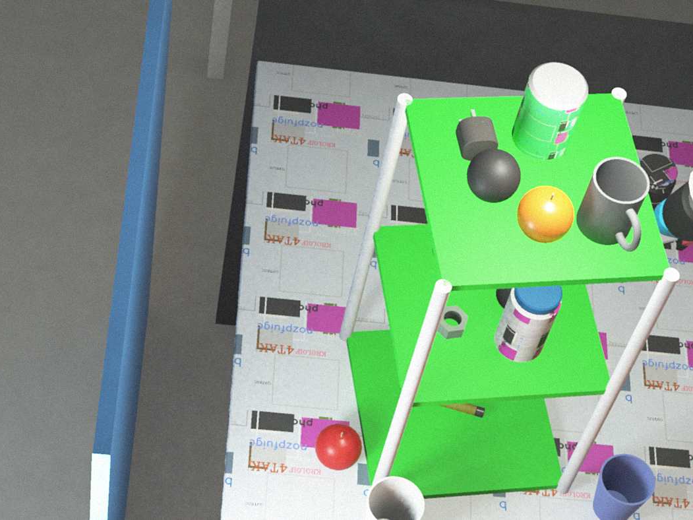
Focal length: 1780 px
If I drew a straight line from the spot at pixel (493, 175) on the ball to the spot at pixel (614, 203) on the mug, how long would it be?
About 0.15 metres.
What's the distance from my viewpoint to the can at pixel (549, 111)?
About 2.14 metres.
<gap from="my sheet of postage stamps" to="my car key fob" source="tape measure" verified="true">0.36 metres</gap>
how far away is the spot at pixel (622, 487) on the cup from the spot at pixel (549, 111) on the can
About 0.72 metres.
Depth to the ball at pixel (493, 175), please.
About 2.13 metres.
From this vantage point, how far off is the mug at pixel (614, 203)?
About 2.1 metres.
